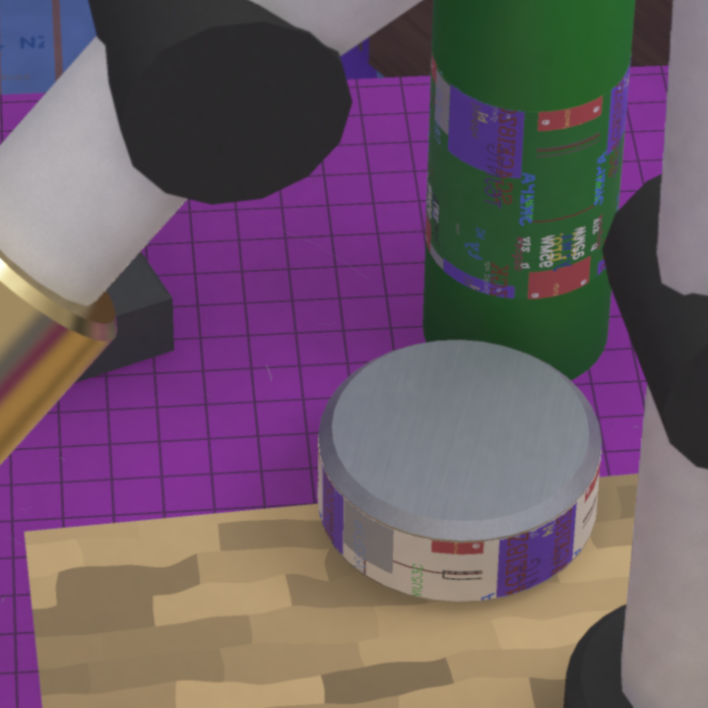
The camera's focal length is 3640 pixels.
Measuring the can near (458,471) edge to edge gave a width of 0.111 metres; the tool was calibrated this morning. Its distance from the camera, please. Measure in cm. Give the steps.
Physical size = 11.1 cm (from the question)
Edge pixels: (318, 471), (599, 471)
Apparent size = 599 - 318 = 281 px
Distance = focal length * physical size / apparent size = 3640 * 11.1 / 281 = 143.8 cm
